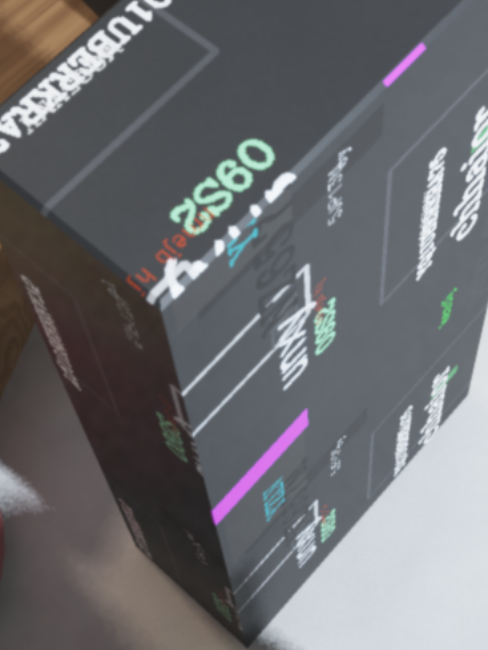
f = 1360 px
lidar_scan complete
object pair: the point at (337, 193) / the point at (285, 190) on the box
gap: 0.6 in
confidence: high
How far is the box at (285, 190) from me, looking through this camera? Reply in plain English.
The camera is separated from the box at (285, 190) by 6 in.

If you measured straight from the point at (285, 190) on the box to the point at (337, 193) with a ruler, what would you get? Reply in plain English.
The 3D distance between the point at (285, 190) on the box and the point at (337, 193) comes to 0.6 in.

